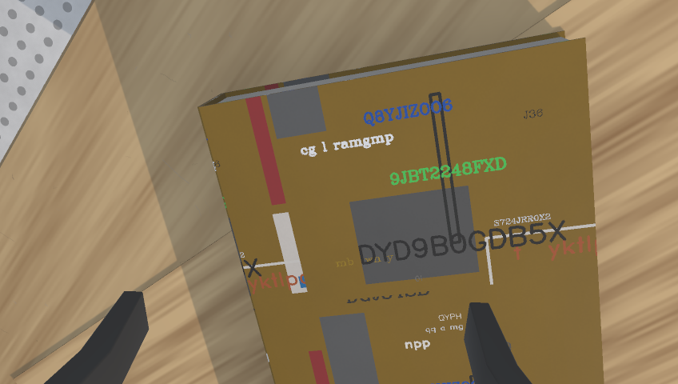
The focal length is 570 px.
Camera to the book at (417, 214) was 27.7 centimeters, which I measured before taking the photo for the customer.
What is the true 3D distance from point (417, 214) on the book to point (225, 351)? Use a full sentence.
The direct distance between point (417, 214) on the book and point (225, 351) works out to 17.1 centimeters.
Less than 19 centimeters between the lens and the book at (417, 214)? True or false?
False.
